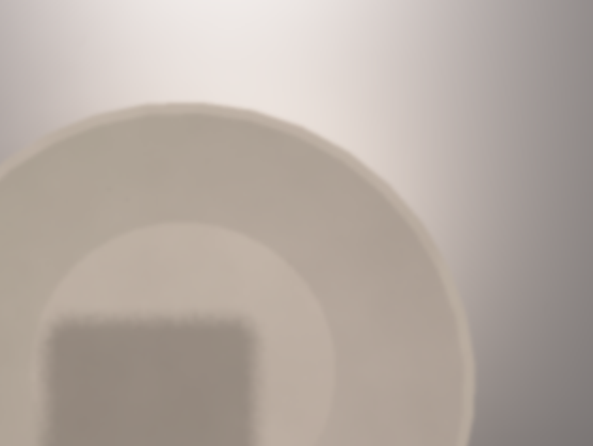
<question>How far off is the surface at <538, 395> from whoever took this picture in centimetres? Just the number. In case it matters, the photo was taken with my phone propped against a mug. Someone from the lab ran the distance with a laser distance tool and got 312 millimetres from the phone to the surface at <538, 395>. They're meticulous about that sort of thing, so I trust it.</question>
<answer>31.2</answer>
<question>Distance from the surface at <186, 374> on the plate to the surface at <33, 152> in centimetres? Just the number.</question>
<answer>8.4</answer>
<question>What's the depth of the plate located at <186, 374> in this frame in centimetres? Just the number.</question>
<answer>29.5</answer>
